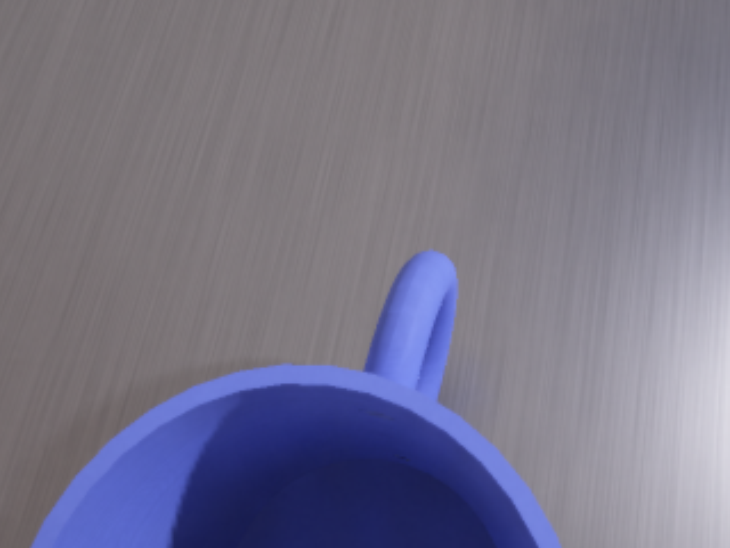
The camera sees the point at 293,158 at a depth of 27 cm.
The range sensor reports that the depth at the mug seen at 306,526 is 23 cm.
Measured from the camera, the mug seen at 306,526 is 23 cm away.
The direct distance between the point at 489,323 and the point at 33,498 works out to 14 cm.
